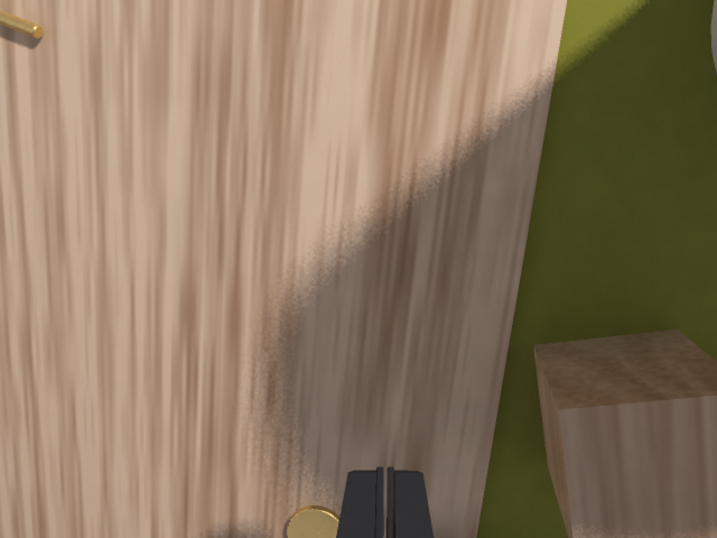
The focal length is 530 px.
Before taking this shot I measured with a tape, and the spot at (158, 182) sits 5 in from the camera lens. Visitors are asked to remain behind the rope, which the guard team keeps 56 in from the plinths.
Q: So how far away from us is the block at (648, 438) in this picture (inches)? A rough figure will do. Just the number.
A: 4
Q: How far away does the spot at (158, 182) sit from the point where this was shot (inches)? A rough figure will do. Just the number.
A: 5
